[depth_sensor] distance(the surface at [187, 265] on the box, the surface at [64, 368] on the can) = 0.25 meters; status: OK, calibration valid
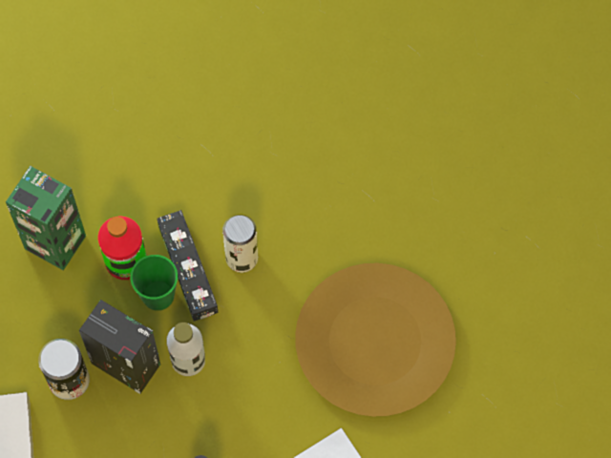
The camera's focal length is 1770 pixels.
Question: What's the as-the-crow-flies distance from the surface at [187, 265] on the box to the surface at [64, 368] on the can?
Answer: 0.25 meters

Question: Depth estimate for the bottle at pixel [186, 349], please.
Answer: 2.43 meters

